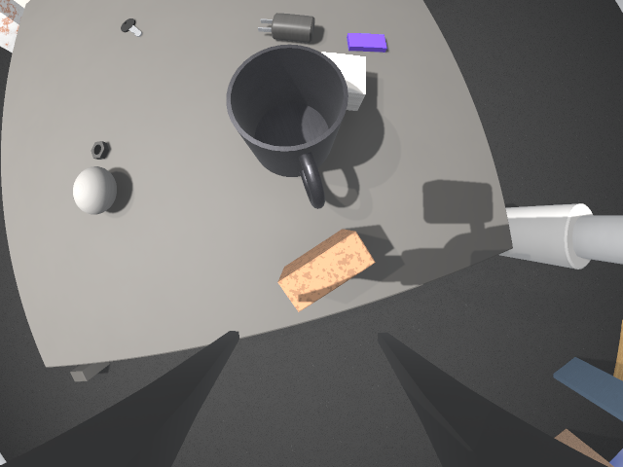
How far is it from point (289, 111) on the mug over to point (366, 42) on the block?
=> about 11.8cm
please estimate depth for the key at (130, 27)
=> about 25.3cm
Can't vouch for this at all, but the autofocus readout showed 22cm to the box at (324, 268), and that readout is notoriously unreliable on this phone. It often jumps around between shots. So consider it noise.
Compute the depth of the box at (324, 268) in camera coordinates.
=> about 20.1cm
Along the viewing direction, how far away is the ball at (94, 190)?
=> about 22.1cm
